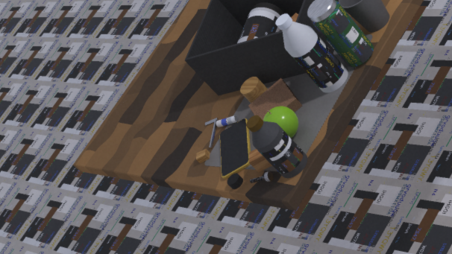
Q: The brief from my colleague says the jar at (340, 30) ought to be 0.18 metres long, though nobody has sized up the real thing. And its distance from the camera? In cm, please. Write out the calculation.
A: Actual span ≈ 15.9 cm
Endpoints: (314, 0), (366, 61)
Apparent span = sqrt((366 - 314)^2 + (61 - 0)^2) = 80 px
Focal length ≈ 1190 px
Distance from the camera = focal length * actual span / apparent span = 1190 * 15.9 / 80 = 236.5 cm
